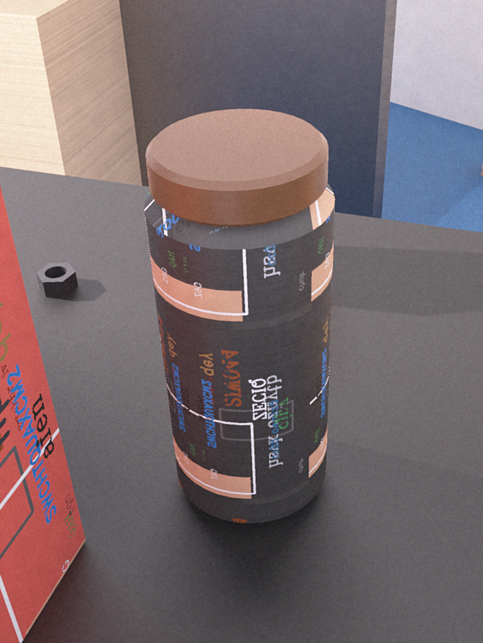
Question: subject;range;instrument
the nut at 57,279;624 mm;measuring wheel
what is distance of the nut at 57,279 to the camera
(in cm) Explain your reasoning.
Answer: Distance from the camera ≈ 62.4 cm (from the question)
There's nothing to calculate: the depth is 62.4 cm.
